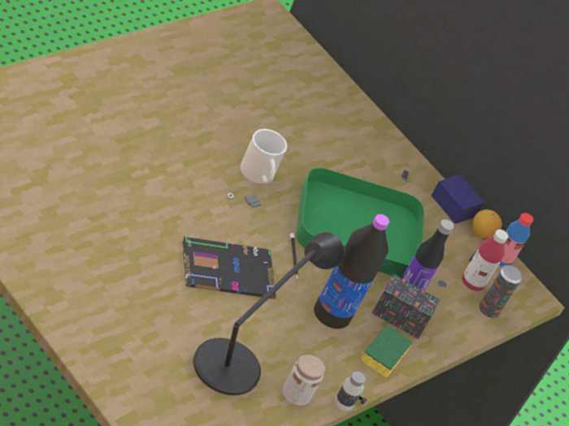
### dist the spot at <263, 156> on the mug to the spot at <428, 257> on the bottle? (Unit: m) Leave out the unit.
0.46

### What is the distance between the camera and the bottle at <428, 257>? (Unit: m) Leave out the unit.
3.83

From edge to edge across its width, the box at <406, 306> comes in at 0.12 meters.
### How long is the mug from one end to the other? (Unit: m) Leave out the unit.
0.13

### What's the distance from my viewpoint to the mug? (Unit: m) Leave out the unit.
4.09

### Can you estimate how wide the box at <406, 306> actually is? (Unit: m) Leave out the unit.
0.12

